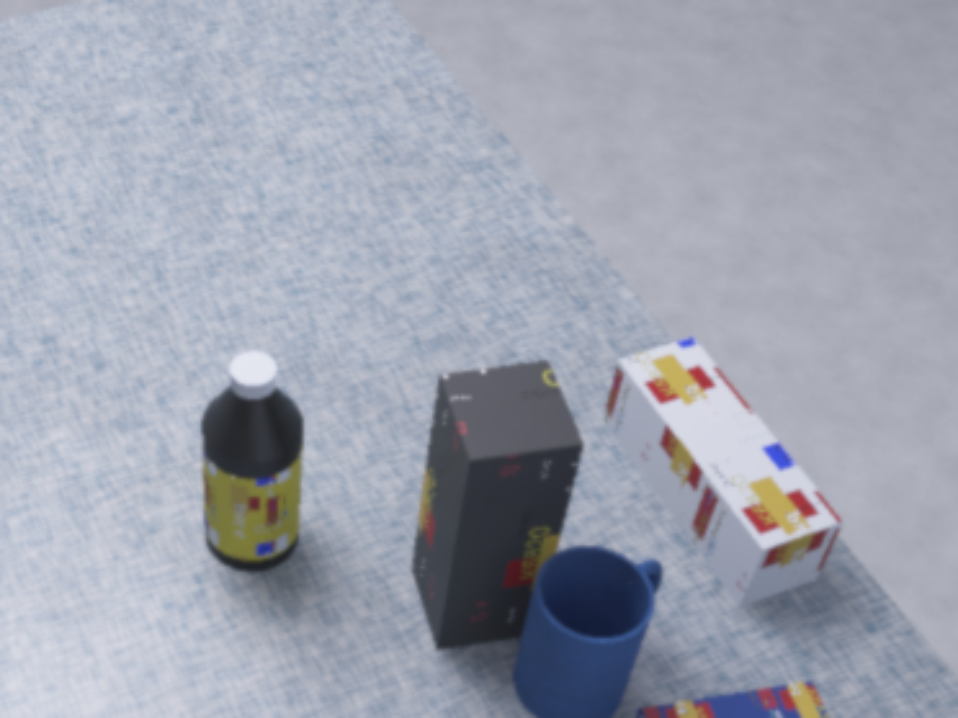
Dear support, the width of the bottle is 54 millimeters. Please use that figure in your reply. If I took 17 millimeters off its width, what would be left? That comes to 37 millimeters.
